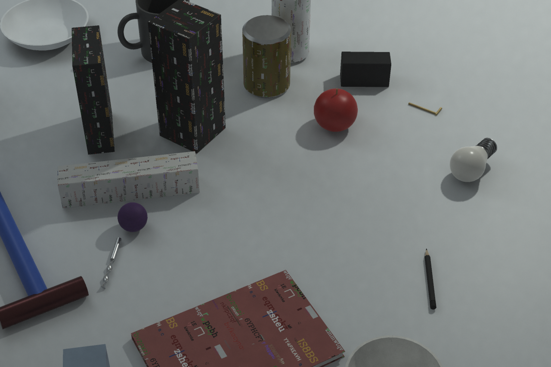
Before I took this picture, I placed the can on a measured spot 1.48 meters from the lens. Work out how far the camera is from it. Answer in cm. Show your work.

Distance from the camera = 148.0 cm (your figure)
So the depth is 148.0 cm.
